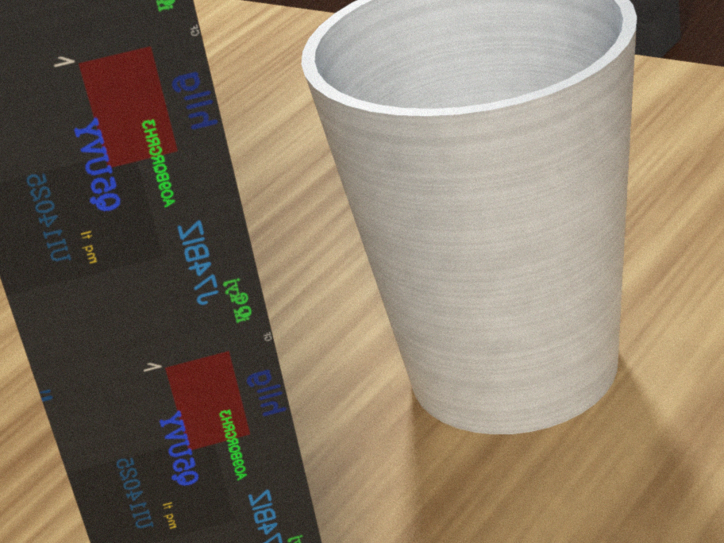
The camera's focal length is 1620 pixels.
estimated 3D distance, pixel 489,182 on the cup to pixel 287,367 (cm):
10.9
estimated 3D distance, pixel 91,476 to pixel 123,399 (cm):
1.6
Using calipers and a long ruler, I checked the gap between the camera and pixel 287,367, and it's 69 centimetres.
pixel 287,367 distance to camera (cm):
69
